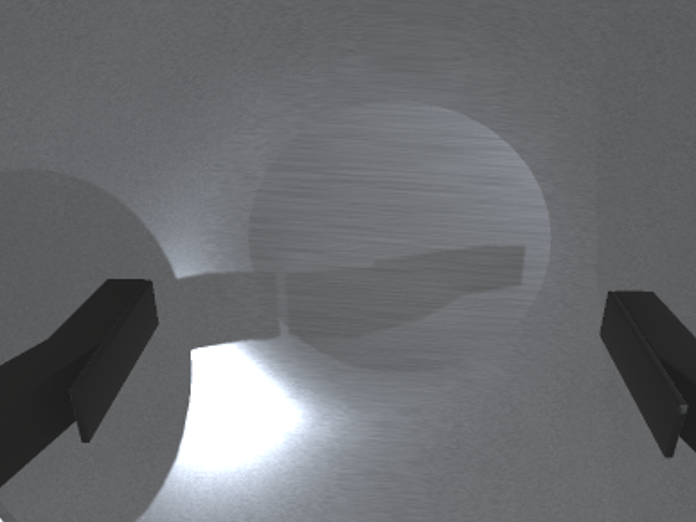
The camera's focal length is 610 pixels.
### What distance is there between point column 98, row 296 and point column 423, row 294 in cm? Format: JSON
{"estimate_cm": 7.5}

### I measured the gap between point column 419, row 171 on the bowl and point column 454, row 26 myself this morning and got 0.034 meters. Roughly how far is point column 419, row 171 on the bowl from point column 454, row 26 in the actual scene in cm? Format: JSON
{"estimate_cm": 3.4}

